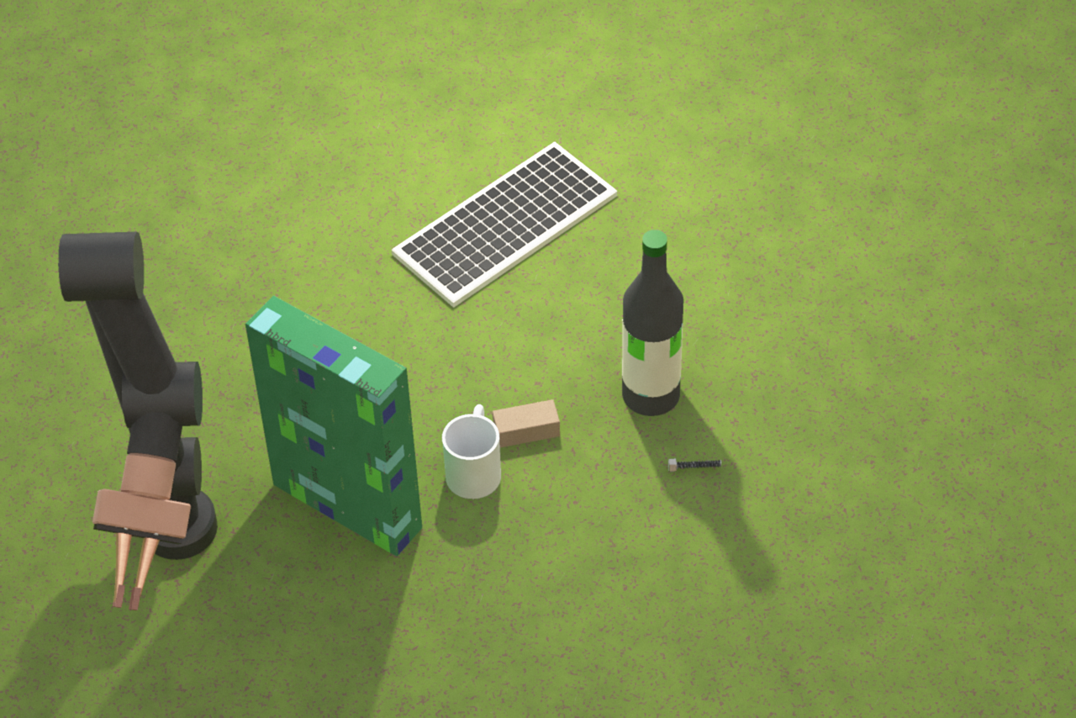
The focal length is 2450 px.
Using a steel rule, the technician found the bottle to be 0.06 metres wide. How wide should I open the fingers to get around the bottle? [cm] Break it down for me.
True size = 6.0 cm (from the question)
There's nothing to calculate: the width is 6.0 cm.
